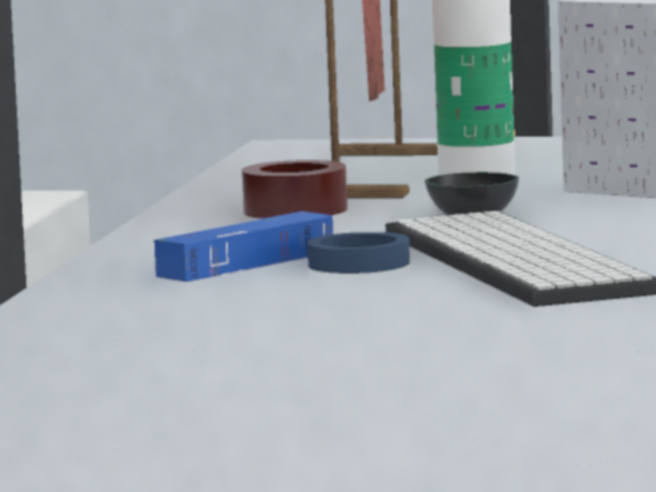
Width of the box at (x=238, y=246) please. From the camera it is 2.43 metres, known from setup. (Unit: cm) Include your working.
Depth ≈ 243.0 cm (your figure)
Edges: (240, 224), (248, 268)
Size in pixels = √((248 - 240)² + (268 - 224)²) = 45 px
Focal length ≈ 3230 px
Real size = depth · size in pixels / focal length = 243.0 · 45 / 3230 = 3.4 cm
